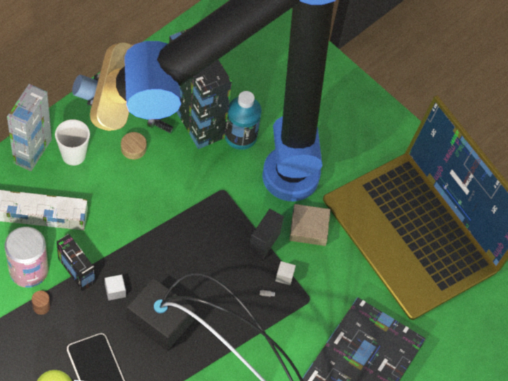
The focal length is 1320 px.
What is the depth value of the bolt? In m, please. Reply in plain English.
The distance between the lens and the bolt is 2.63 metres.
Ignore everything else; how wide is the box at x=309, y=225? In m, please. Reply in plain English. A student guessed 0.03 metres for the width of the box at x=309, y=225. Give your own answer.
The physical width of the box at x=309, y=225 comes out to 0.07 metres.
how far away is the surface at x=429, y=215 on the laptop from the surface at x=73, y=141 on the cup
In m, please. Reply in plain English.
A straight line from the surface at x=73, y=141 on the cup to the surface at x=429, y=215 on the laptop would be 0.71 metres long.
